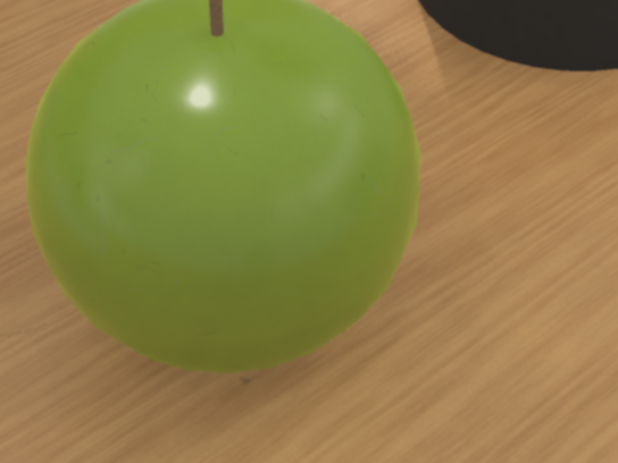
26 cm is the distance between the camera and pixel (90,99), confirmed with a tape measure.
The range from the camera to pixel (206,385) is 29.9 cm.
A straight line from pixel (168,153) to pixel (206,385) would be 6.8 cm long.
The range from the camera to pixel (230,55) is 25.8 cm.
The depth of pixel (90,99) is 26 cm.
